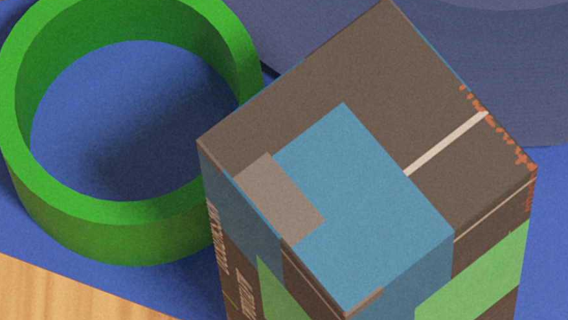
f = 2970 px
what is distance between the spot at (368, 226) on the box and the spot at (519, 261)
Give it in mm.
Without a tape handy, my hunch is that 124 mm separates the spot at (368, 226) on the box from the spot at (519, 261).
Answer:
The segment joining the spot at (368, 226) on the box and the spot at (519, 261) has a length of 102 mm.
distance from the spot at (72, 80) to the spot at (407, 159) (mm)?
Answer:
As the crow flies, the spot at (72, 80) to the spot at (407, 159) is 247 mm.
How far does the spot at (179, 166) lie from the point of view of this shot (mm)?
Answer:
The spot at (179, 166) has a depth from the camera of 1040 mm.
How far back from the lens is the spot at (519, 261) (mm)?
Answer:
Relative to the camera, the spot at (519, 261) sits at a depth of 914 mm.
